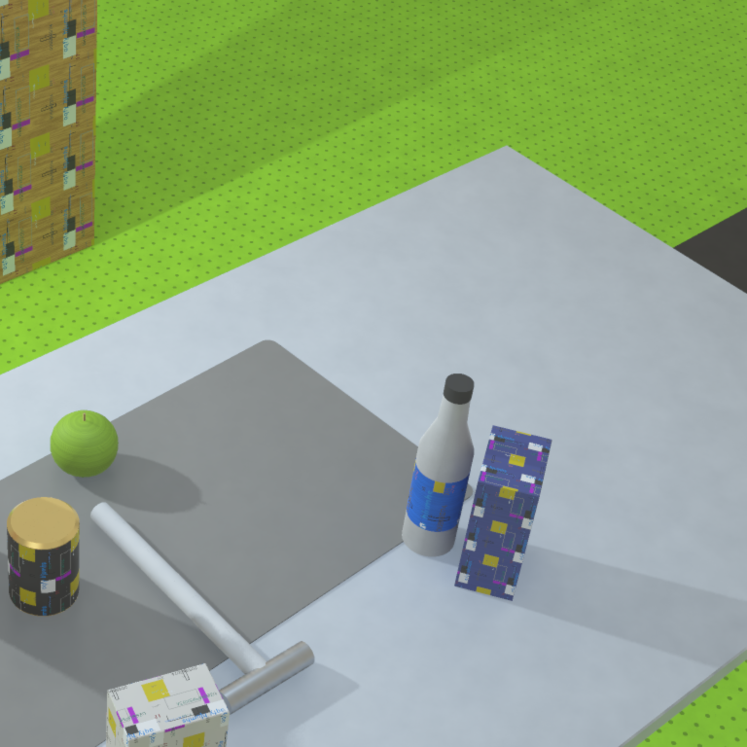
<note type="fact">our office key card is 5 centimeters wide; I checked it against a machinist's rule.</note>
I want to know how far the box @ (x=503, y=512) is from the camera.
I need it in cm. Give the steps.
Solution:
Real size ≈ 6.3 cm
Opposite edges: (472, 505), (532, 520)
Size in pixels = √((532 - 472)² + (520 - 505)²) = 62 px
Focal length ≈ 1650 px
Distance from the camera = focal length · real size / size in pixels = 1650 · 6.3 / 62 = 167.7 cm
